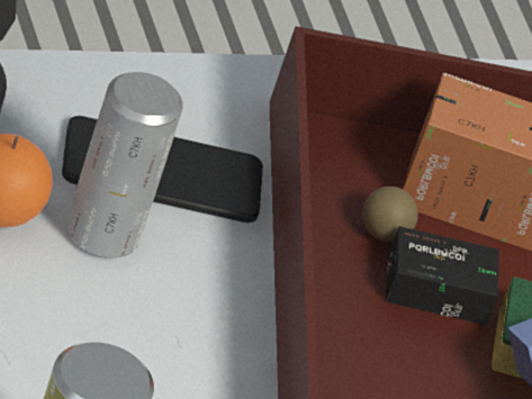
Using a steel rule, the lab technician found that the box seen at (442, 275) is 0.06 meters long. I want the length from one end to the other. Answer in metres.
0.06
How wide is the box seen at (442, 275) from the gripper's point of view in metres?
0.04
